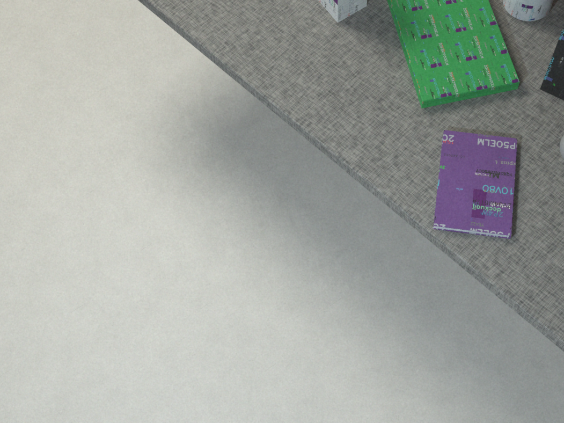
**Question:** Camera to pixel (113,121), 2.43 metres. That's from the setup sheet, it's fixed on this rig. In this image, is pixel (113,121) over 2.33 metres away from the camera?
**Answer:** yes

